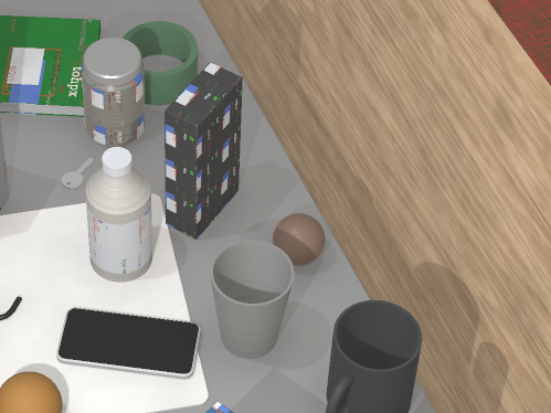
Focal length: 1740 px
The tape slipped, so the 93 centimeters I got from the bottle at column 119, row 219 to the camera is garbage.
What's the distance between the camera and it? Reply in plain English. Measured from the camera, the bottle at column 119, row 219 is 179 centimeters away.
